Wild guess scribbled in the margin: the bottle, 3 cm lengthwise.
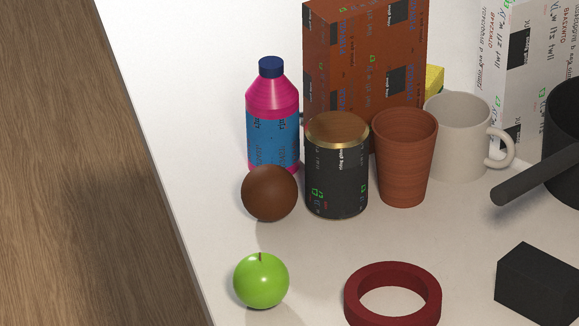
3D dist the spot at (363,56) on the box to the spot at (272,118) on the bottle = 13 cm.
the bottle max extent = 13 cm.
